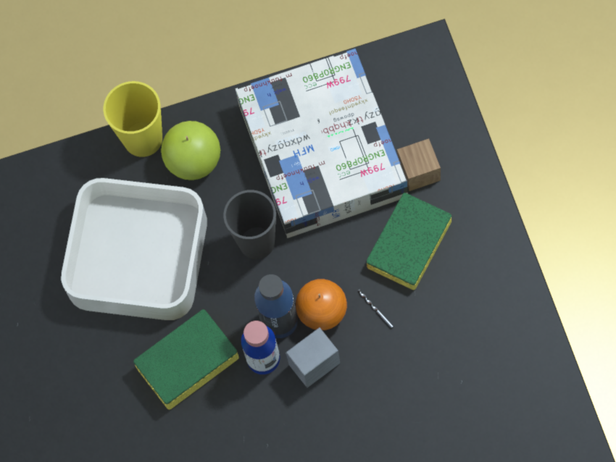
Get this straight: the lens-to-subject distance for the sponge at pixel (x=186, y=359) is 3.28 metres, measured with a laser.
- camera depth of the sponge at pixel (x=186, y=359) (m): 3.28
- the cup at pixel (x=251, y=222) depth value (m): 3.37
